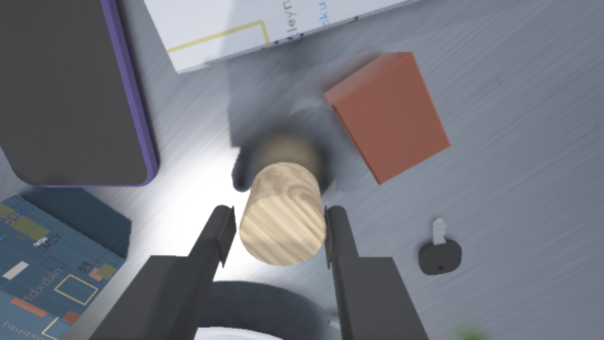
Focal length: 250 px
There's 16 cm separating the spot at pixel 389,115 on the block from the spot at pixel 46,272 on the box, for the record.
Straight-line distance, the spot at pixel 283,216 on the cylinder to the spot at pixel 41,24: 10.9 cm.
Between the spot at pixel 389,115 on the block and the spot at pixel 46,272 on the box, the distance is 16 cm.
